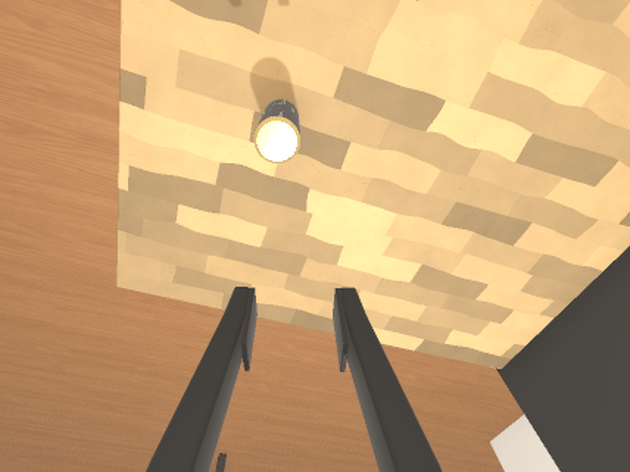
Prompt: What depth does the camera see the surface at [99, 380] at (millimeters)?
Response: approx. 1767 millimetres

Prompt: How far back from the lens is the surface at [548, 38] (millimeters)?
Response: approx. 424 millimetres

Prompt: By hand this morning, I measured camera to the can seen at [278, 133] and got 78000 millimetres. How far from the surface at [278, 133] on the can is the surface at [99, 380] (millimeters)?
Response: approx. 2138 millimetres

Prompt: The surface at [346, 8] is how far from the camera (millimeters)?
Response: approx. 387 millimetres

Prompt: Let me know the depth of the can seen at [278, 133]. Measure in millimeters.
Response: About 334 millimetres, going by the photo. Is 78000 millimetres a typo?

